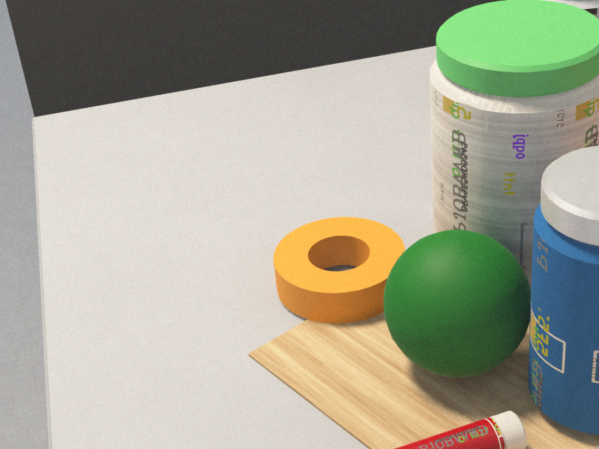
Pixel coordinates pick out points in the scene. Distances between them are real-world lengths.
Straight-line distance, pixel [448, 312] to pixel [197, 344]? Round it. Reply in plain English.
Going straight from pixel [448, 312] to pixel [197, 344] covers 14 cm.
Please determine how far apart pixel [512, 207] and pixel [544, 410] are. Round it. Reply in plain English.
The direct distance between pixel [512, 207] and pixel [544, 410] works out to 9 cm.
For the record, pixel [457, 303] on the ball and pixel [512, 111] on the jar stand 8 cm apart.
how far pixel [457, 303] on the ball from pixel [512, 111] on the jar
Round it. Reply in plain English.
Taking depth into account, pixel [457, 303] on the ball and pixel [512, 111] on the jar are 8 cm apart.
